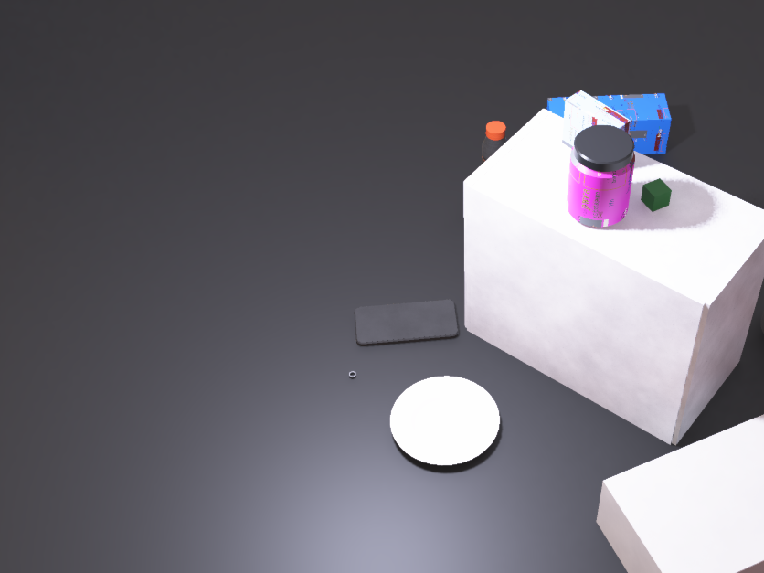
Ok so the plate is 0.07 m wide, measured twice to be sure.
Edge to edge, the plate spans 0.07 m.
